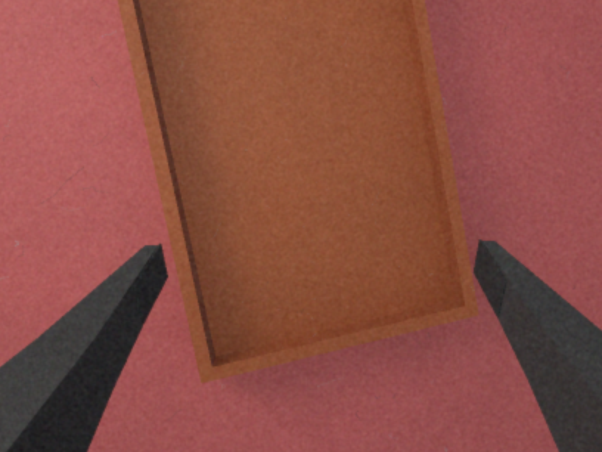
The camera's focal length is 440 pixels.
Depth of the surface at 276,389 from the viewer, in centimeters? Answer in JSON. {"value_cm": 25.7}
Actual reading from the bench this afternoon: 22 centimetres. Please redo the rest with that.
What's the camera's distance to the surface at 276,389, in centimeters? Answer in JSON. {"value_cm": 22}
